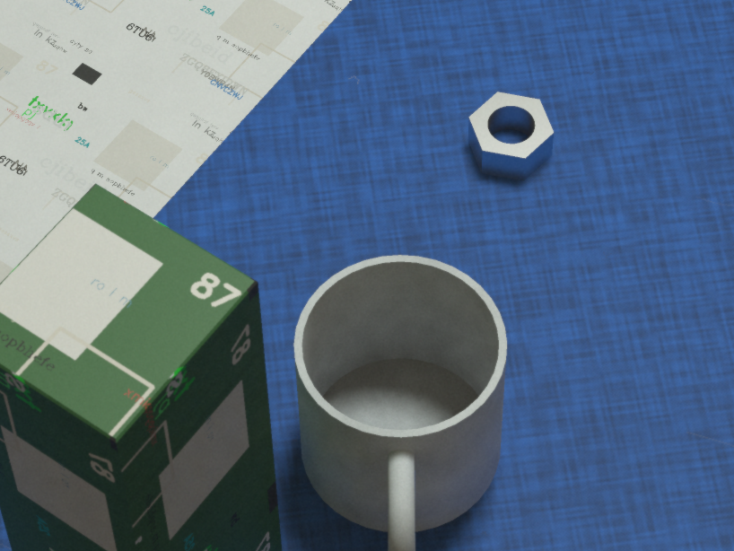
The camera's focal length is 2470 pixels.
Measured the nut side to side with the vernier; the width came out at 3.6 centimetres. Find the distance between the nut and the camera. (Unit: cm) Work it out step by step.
Physical span ≈ 3.6 cm (as stated)
Edges: (469, 128), (552, 143)
Span in the image = √((552 − 469)² + (143 − 128)²) = 84 px
Depth = focal length × physical span / span in the image = 2470 × 3.6 / 84 = 105.9 cm
